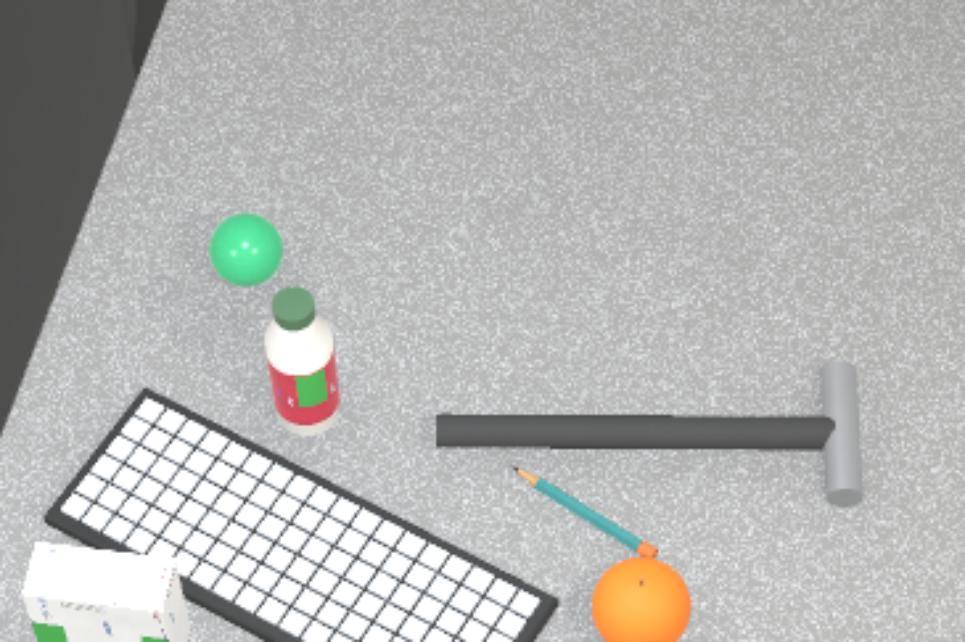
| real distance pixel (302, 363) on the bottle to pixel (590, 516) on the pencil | 24 centimeters |
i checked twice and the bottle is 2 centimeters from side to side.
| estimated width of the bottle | 2 centimeters |
